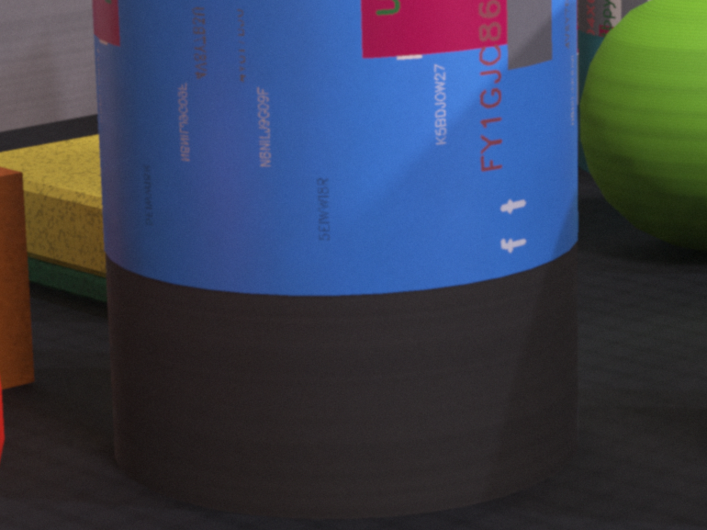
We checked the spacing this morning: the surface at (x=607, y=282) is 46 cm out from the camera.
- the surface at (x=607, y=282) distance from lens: 46 cm
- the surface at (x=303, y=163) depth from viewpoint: 32.6 cm
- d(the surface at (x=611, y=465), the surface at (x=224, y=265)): 6.6 cm
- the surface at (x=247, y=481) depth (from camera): 33.9 cm
